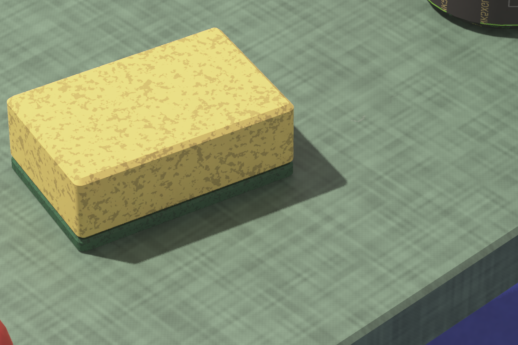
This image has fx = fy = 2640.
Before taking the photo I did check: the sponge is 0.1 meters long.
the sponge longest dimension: 0.1 meters
